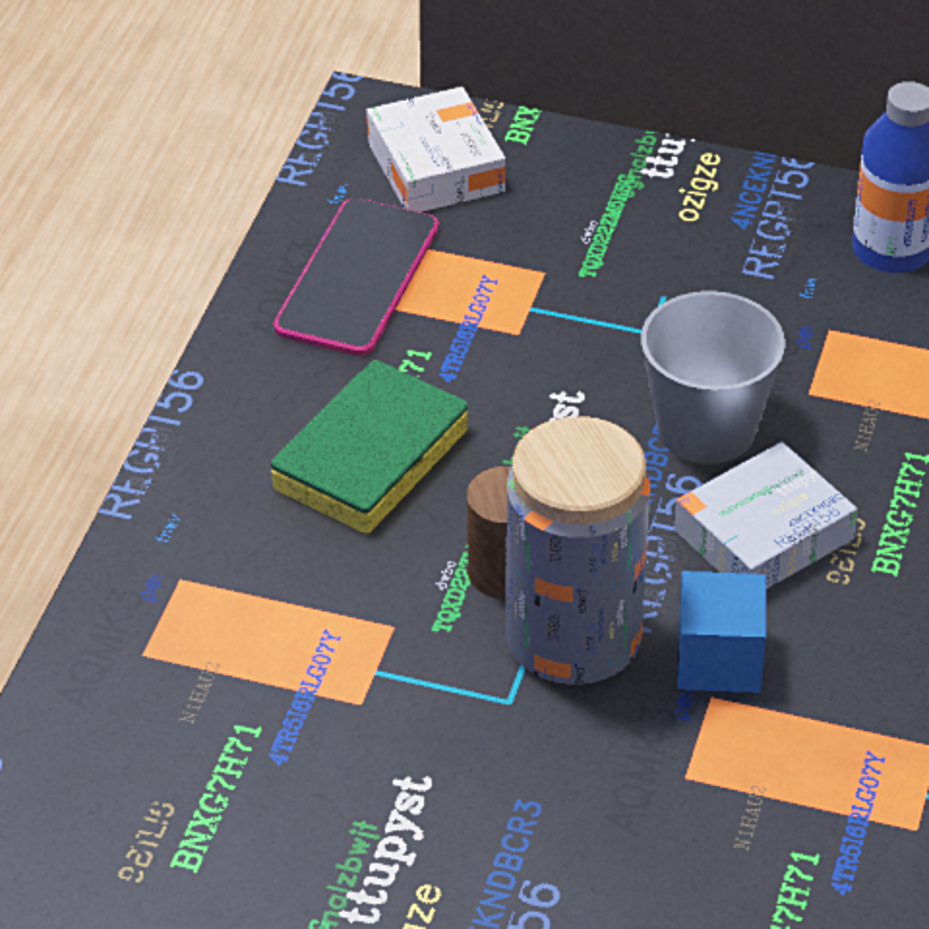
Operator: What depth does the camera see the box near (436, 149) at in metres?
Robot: 2.13 meters.
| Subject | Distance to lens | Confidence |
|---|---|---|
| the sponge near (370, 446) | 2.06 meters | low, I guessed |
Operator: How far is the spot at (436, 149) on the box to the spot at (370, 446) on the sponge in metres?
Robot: 0.28 meters.
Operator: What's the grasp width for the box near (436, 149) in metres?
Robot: 0.08 meters.
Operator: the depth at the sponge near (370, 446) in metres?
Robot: 1.94 meters.
